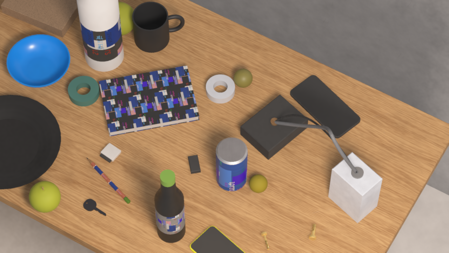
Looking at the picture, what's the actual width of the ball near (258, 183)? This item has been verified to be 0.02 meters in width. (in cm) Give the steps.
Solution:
Real span ≈ 2.0 cm (given)
Answer: 2.0 cm
